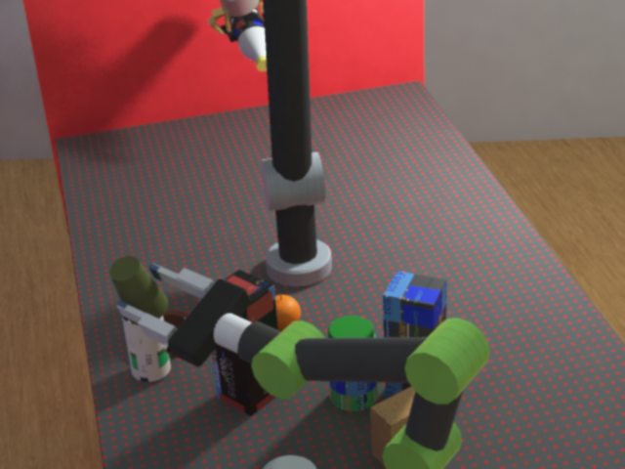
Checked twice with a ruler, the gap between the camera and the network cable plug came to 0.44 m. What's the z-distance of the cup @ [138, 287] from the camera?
1.7 m
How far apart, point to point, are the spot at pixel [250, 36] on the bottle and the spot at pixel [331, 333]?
0.82 m
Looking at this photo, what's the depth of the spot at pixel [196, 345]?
1.61 m
